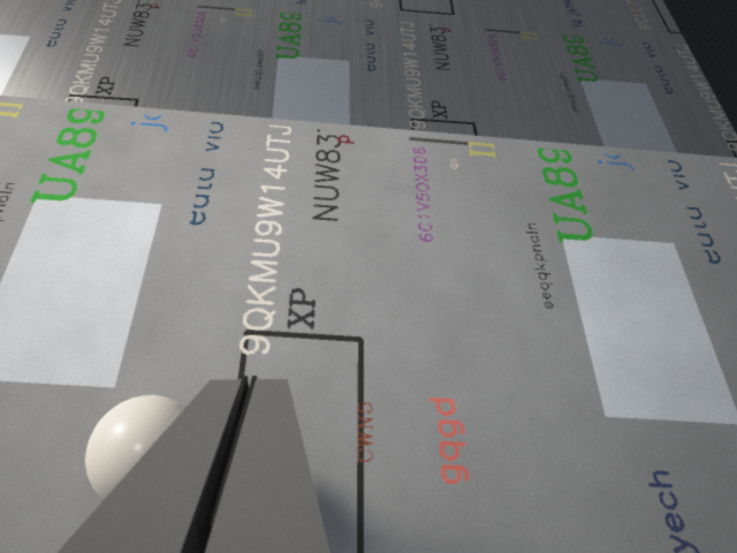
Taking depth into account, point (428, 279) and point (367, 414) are 5.8 centimeters apart.
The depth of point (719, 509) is 15.5 centimeters.
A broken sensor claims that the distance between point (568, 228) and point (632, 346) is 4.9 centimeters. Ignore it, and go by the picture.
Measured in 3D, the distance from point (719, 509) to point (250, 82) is 24.7 centimeters.
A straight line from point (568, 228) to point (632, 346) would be 5.3 centimeters long.
